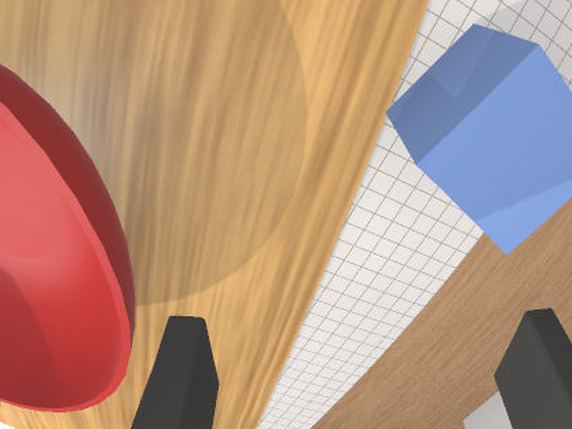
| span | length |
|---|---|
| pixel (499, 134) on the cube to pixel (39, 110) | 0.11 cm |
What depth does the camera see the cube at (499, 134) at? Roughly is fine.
Somewhere near 0.09m.
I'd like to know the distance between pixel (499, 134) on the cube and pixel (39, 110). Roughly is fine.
That 0.11 cm doesn't fit this picture. I'd estimate 0.11m.
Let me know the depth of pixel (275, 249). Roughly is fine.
0.16m from the camera.
